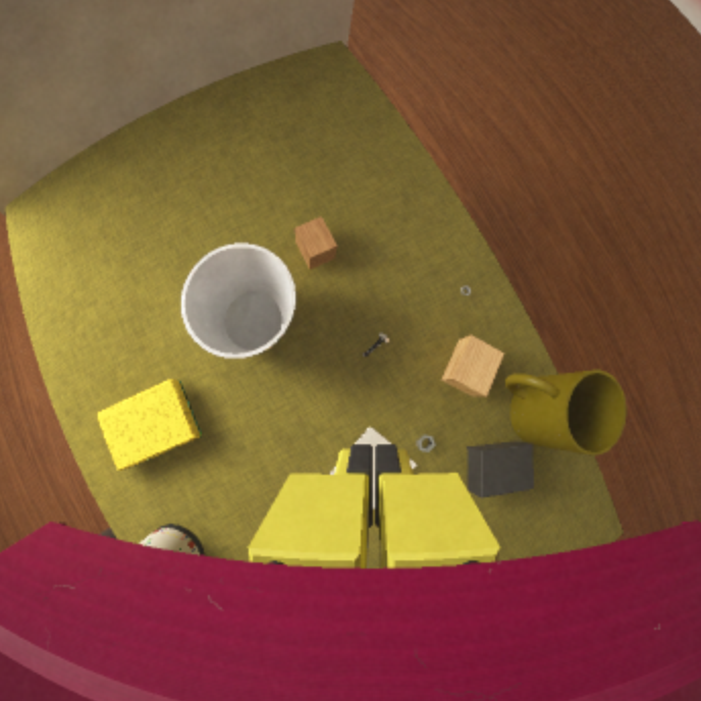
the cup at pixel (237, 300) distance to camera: 38 cm.
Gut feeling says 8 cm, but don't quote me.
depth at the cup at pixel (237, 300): 38 cm.
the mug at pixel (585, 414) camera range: 37 cm.
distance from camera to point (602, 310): 123 cm.
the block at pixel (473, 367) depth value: 37 cm.
